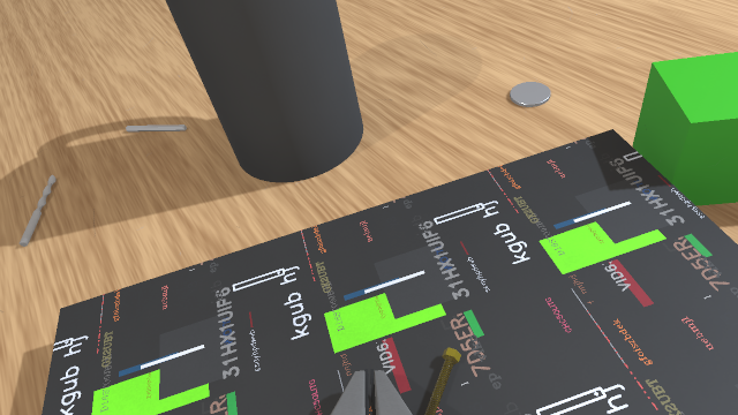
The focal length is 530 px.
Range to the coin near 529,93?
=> 11.1 in
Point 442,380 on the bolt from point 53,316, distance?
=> 6.9 in
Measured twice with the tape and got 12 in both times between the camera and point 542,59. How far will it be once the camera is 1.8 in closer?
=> 10.2 in
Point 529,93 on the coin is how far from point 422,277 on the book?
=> 5.6 in
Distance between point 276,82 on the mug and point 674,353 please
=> 6.9 in
